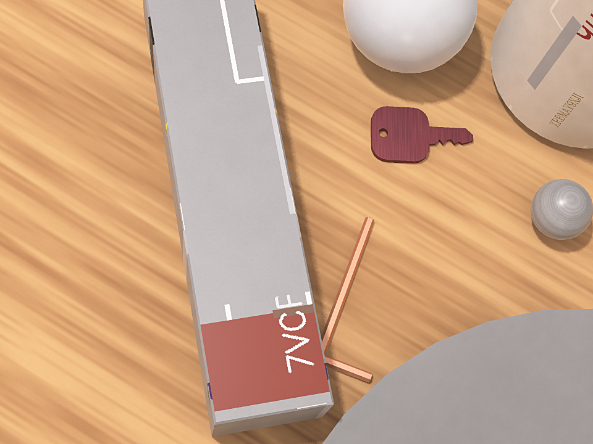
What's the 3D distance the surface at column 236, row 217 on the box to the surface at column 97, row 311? 7.2 centimetres.
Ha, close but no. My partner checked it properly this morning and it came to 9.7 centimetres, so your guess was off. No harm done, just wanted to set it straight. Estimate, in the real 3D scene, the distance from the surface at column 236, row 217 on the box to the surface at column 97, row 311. 9.7 centimetres.
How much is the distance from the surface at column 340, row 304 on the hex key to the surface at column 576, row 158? 17.2 centimetres.
